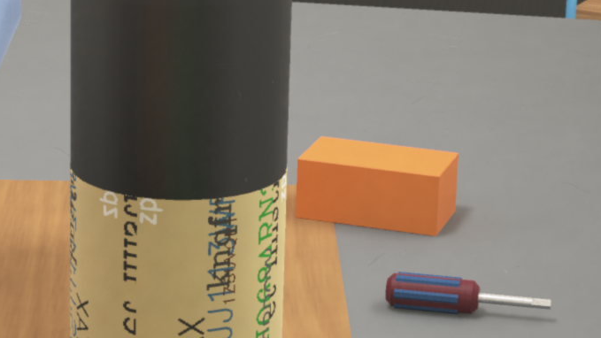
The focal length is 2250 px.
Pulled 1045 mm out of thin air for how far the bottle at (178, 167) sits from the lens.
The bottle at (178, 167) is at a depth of 868 mm.
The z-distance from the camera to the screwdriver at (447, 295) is 1179 mm.
